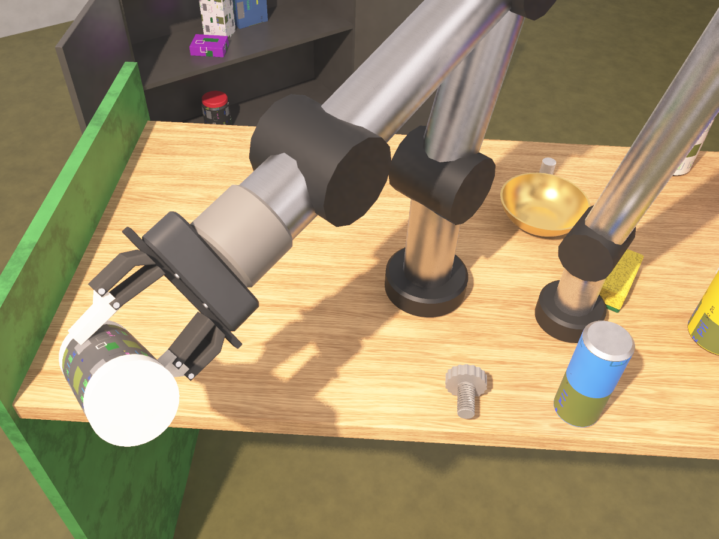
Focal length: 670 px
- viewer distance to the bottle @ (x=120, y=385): 17 inches
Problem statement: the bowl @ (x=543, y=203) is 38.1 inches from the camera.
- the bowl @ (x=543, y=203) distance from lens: 38.1 inches
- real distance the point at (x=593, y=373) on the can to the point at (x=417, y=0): 53.9 inches
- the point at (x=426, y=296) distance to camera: 31.4 inches
